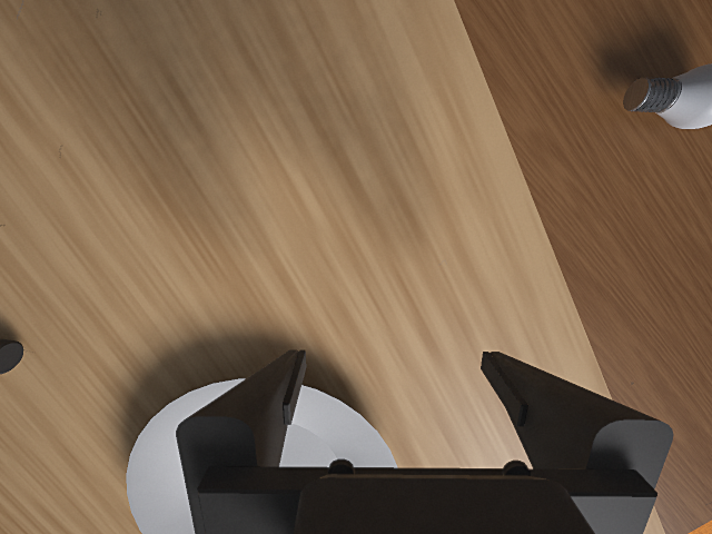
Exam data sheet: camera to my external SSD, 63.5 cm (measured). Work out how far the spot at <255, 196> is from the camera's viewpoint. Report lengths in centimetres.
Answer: 13.9 cm
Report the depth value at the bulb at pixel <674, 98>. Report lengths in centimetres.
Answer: 11.6 cm
